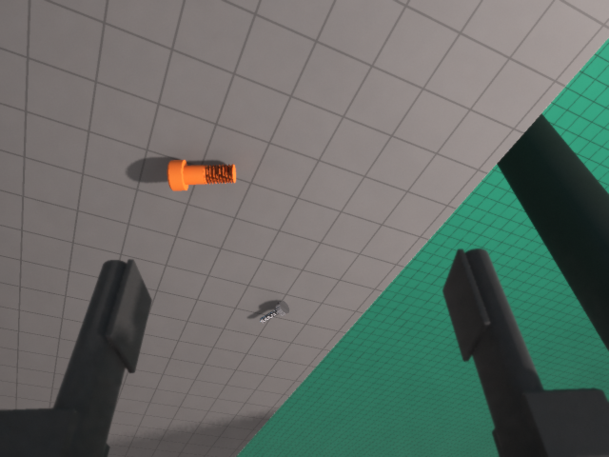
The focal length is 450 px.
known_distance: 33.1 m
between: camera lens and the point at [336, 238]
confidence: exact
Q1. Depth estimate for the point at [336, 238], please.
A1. It looks closer to 33.1 cm, so I'd double-check that 33.1 m.

